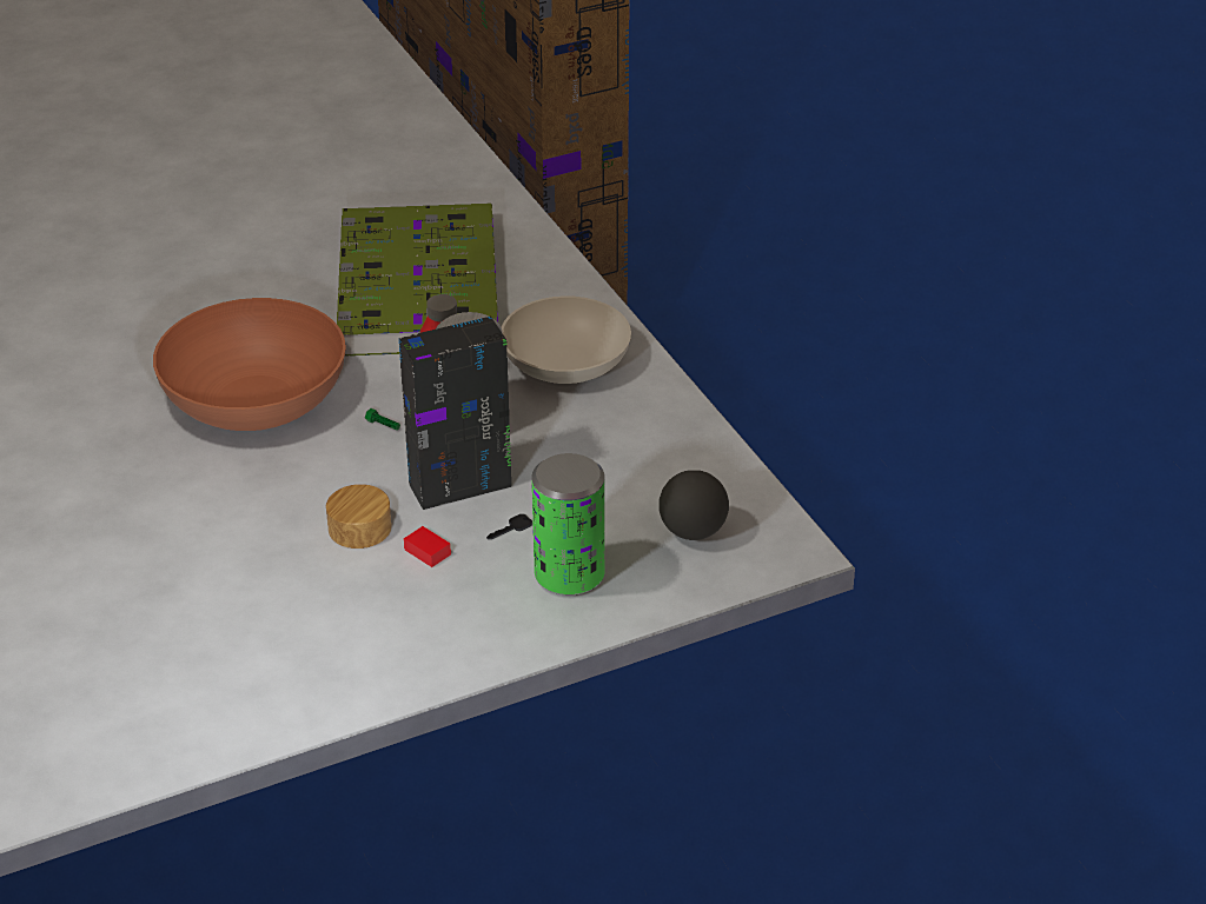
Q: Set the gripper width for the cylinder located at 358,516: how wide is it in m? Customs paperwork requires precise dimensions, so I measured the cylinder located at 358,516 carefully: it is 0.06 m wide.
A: 0.06 m
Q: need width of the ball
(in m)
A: 0.07 m wide.
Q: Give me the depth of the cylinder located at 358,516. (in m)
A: That's 2.09 m.
